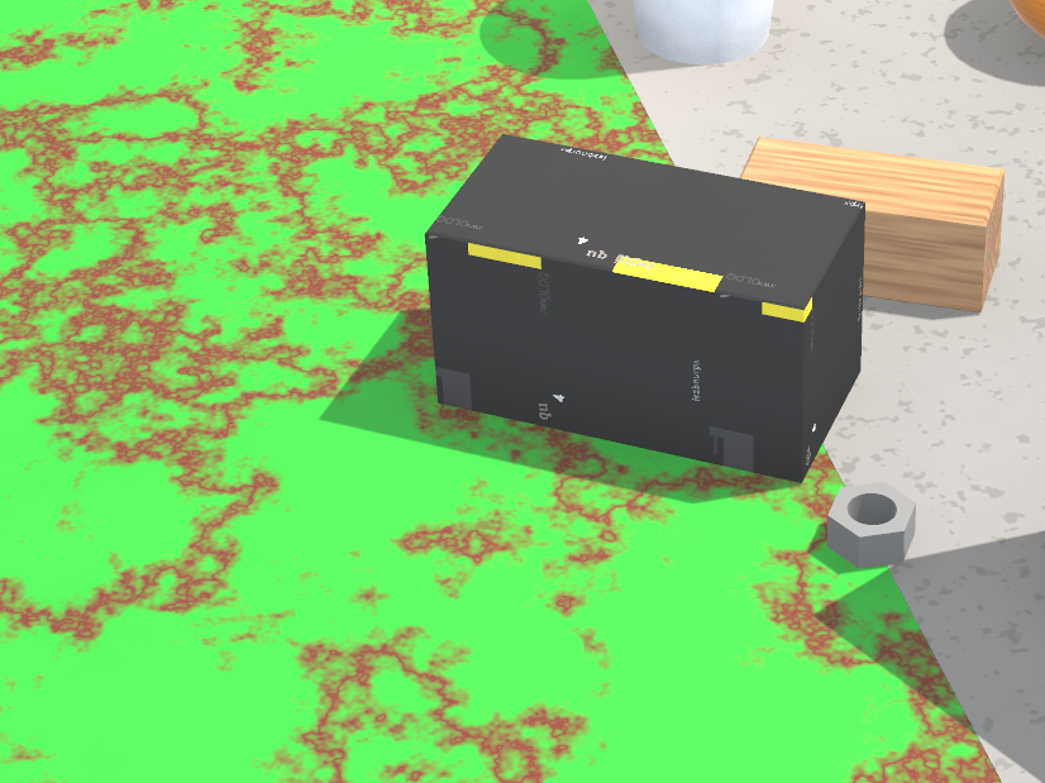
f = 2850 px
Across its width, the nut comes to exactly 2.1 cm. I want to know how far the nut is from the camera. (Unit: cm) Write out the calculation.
Physical size = 2.1 cm (given)
Endpoints: (828, 525), (914, 525)
Apparent size = 914 - 828 = 86 px
Distance = focal length * physical size / apparent size = 2850 * 2.1 / 86 = 69.6 cm
